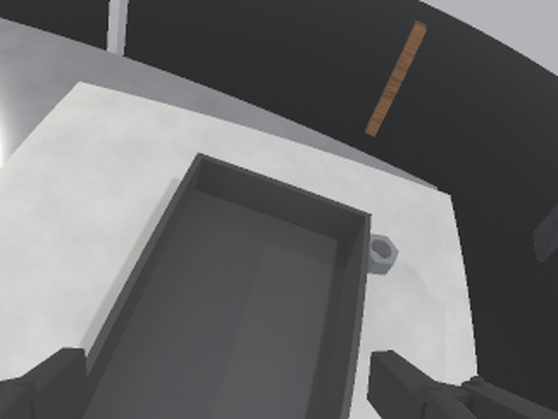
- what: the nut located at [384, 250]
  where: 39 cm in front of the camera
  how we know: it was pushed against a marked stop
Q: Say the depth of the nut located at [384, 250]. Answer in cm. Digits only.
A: 39
